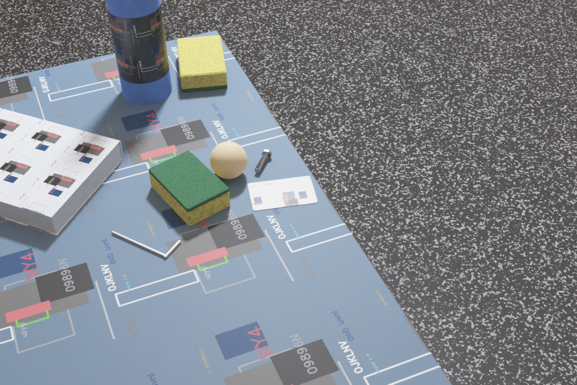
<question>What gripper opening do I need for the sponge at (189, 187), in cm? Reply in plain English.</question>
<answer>Something like 7 cm.</answer>
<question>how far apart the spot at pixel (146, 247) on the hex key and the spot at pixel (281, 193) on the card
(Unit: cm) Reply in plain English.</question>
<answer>Straight line: 19.4 cm.</answer>
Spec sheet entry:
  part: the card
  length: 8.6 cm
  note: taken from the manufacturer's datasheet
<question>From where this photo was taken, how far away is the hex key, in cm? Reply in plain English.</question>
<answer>That's 100.1 cm.</answer>
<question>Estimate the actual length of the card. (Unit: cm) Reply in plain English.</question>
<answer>8.6 cm end to end.</answer>
